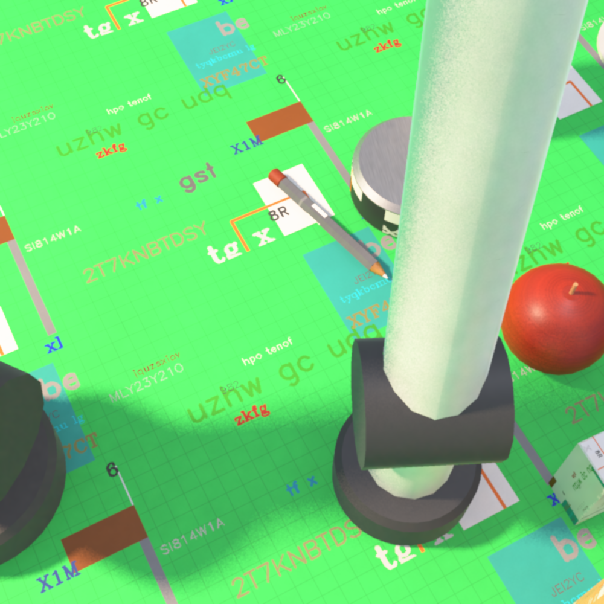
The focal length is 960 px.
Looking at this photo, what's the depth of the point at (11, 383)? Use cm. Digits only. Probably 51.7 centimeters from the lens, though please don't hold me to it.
45.4
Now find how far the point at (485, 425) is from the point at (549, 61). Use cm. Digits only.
19.7
